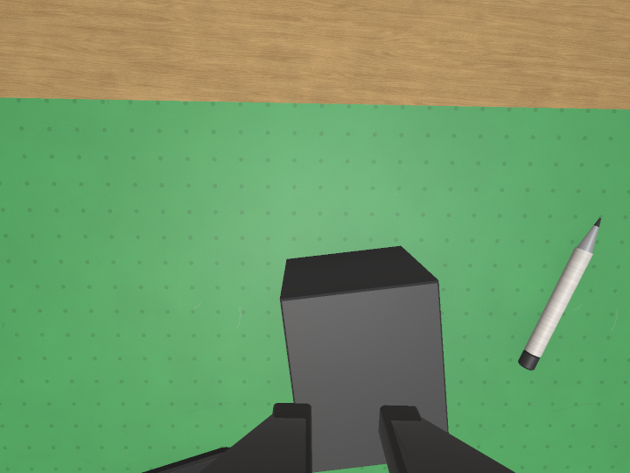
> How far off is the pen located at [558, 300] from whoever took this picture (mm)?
approximately 245 millimeters
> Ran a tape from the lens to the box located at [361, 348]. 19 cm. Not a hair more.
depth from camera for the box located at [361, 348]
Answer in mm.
190 millimeters
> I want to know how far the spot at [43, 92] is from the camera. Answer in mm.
approximately 1084 millimeters
